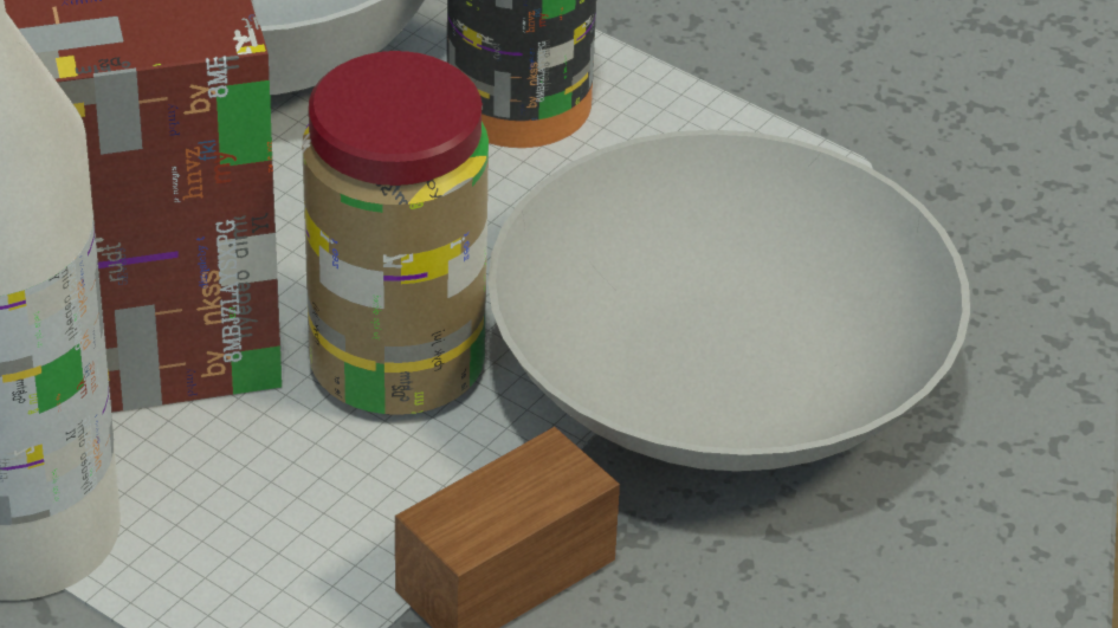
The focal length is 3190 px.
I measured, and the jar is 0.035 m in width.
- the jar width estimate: 0.035 m.
